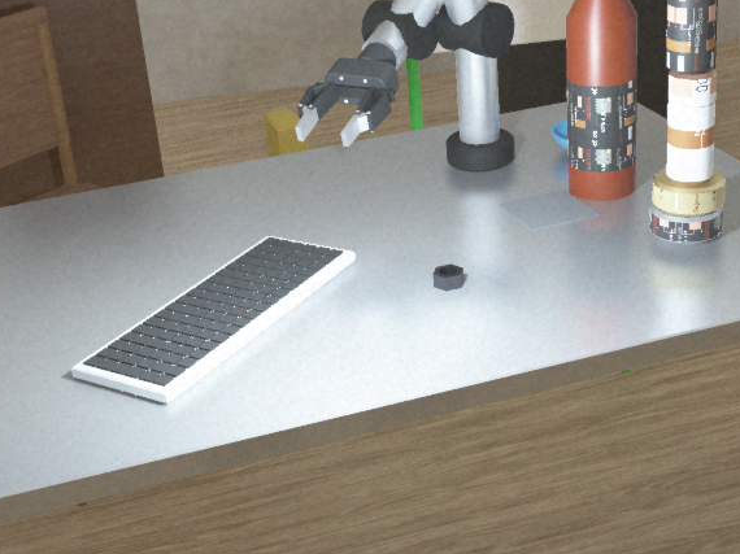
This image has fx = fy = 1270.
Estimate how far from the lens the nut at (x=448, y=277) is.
~1.45 metres
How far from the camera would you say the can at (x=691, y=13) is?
~1.4 metres
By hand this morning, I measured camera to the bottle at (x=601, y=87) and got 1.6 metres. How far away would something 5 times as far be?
8 metres
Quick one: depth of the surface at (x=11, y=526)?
~2.46 metres
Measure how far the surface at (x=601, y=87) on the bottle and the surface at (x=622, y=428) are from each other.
~1.16 metres
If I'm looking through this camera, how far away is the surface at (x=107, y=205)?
~1.8 metres
